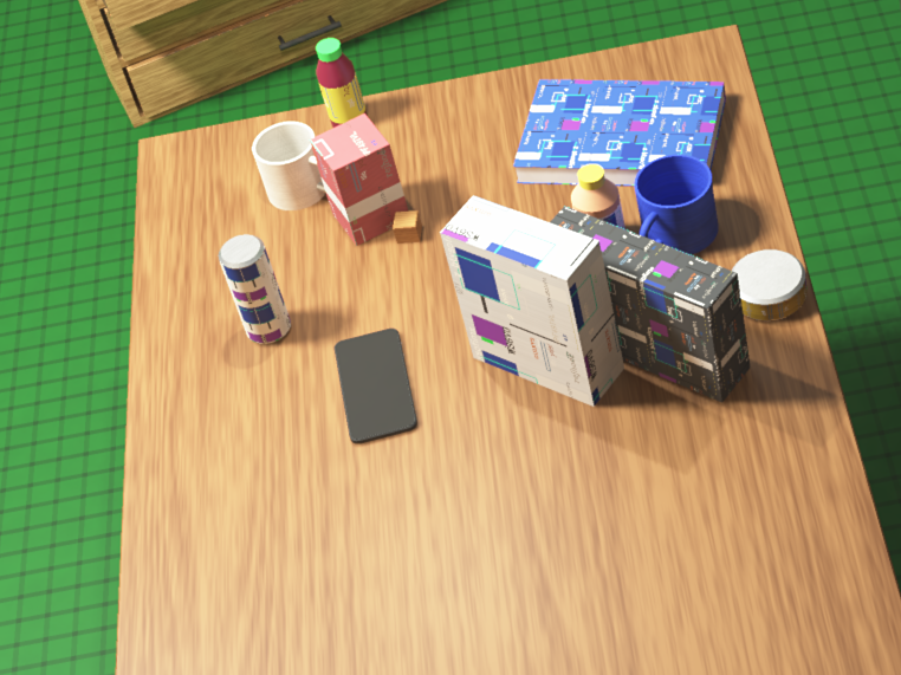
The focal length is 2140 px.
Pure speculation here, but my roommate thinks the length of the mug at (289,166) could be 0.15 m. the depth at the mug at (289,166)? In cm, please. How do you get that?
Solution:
True size ~ 11.1 cm
Edge pixels: (279, 123), (297, 210)
Size in the image = sqrt((297 - 279)**2 + (210 - 123)**2) = 89 px
Distance from the camera = focal length * true size / size in the image = 2140 * 11.1 / 89 = 266.9 cm
